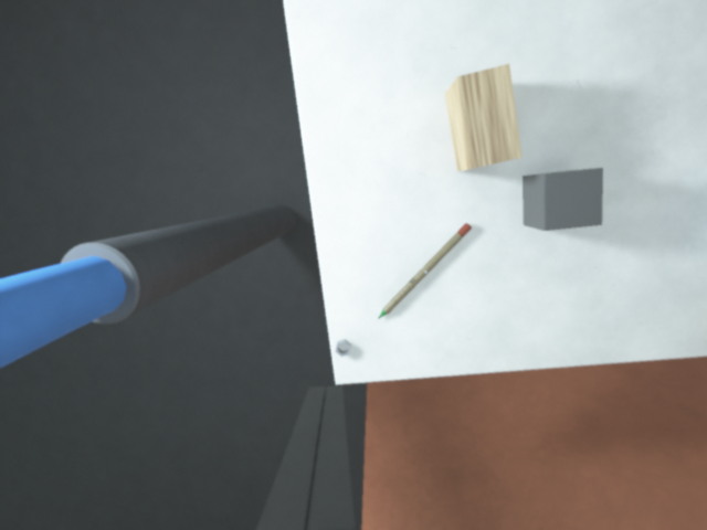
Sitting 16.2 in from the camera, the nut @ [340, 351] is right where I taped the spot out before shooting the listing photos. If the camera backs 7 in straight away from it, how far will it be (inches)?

23.2

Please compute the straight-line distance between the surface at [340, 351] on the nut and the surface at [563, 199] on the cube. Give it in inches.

10.4

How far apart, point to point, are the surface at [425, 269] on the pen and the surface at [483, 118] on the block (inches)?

5.9

